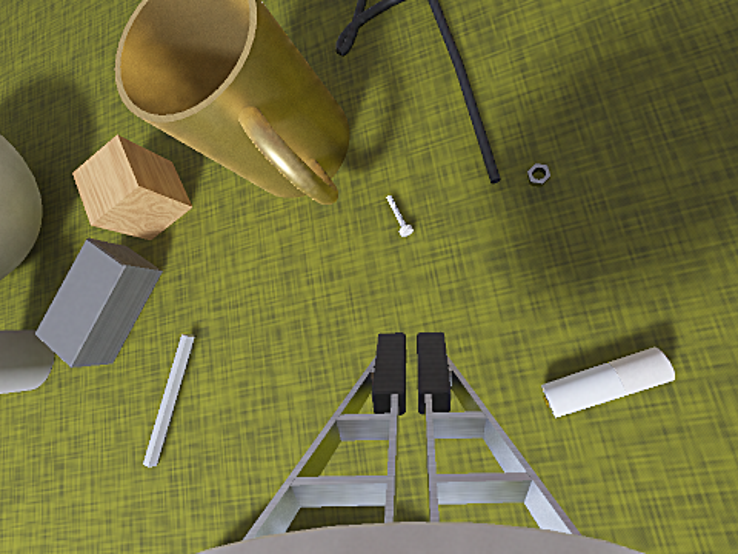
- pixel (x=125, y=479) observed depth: 23.6 centimetres
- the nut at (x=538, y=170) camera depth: 16.4 centimetres
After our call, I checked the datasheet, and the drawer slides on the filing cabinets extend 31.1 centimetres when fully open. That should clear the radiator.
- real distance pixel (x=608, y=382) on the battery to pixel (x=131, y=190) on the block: 26.4 centimetres
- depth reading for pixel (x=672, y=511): 12.5 centimetres
